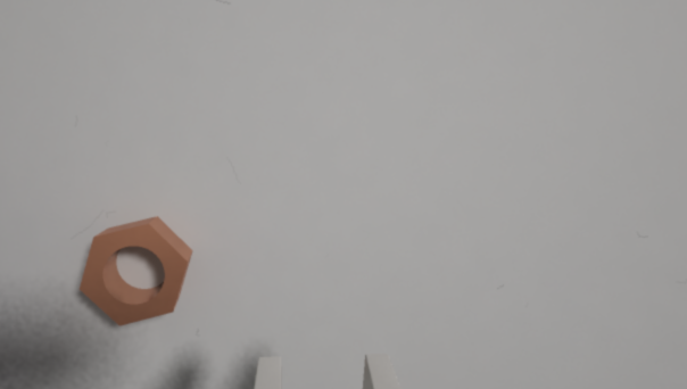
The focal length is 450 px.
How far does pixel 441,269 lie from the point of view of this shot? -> Estimated at 22.7cm.
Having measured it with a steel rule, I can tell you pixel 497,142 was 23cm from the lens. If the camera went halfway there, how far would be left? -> Going by the figure you gave, it's 11.5cm.
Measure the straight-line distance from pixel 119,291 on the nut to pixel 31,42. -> Straight line: 11.3cm.
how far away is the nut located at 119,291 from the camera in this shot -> The depth is 18.4cm.
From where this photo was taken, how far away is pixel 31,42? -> 17.7cm from the camera.
